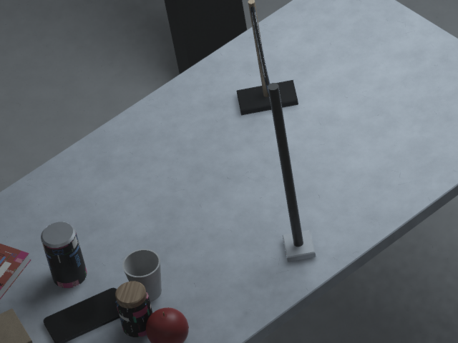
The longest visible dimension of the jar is 11 centimetres.
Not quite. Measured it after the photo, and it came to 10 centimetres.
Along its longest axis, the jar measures 10 centimetres.
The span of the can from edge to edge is 6 centimetres.
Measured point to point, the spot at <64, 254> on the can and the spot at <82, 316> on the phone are 11 centimetres apart.
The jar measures 5 centimetres across.
